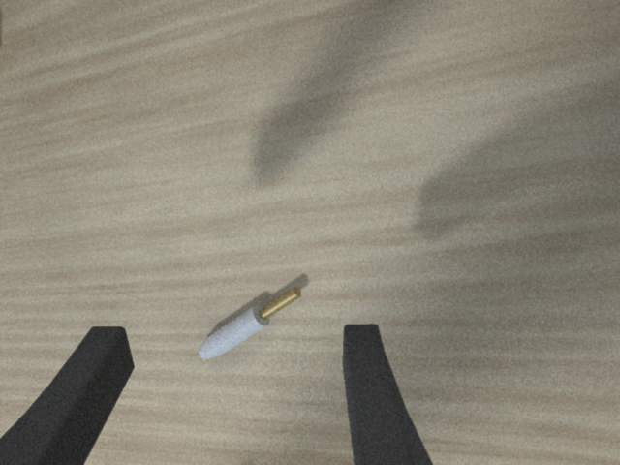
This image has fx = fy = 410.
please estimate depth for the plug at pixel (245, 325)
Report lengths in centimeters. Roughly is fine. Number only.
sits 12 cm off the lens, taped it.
12

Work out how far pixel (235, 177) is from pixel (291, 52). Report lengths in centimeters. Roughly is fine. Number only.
4

